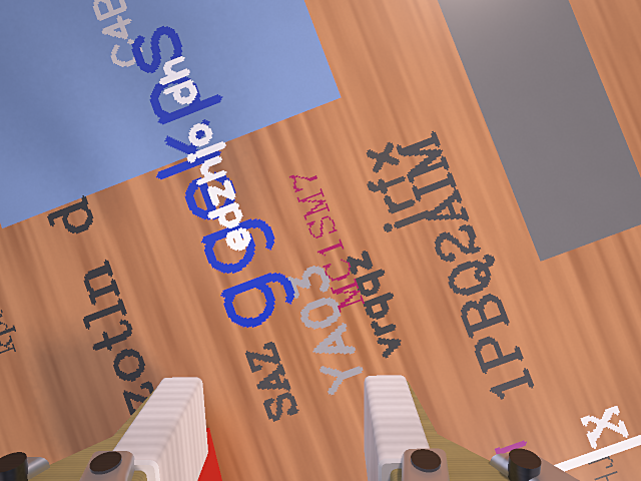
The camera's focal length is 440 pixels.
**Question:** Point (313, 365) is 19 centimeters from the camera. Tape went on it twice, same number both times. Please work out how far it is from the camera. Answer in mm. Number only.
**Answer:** 190

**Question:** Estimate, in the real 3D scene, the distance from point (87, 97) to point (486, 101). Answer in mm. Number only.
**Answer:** 176

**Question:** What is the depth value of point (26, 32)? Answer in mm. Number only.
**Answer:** 200

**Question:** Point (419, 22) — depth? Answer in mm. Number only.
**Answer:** 192

